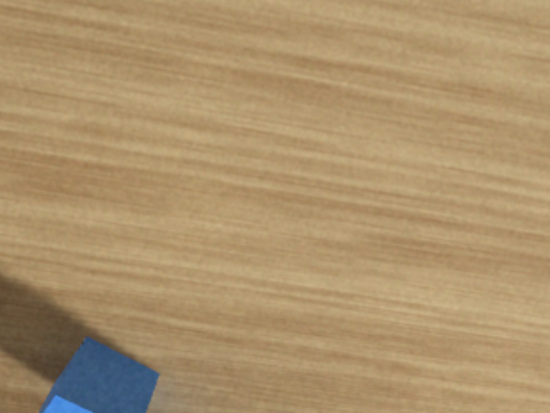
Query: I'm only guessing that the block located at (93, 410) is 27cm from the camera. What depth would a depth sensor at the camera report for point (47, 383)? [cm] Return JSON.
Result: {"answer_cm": 23.2}
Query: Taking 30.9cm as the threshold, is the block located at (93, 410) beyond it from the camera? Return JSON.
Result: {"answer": false}
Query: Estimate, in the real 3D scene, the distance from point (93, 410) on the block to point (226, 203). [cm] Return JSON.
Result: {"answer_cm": 7.6}
